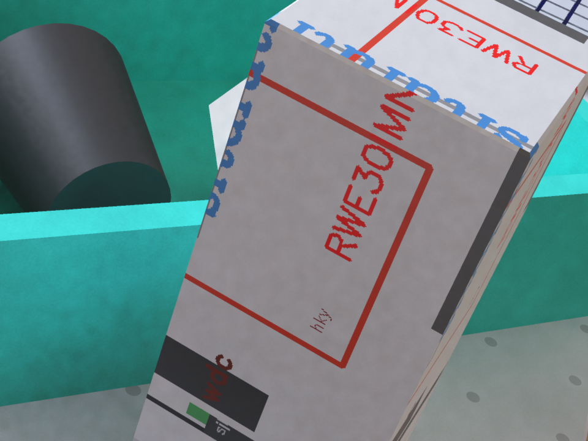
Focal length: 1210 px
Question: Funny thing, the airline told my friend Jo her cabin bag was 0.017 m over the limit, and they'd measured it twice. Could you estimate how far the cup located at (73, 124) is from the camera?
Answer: 0.441 m

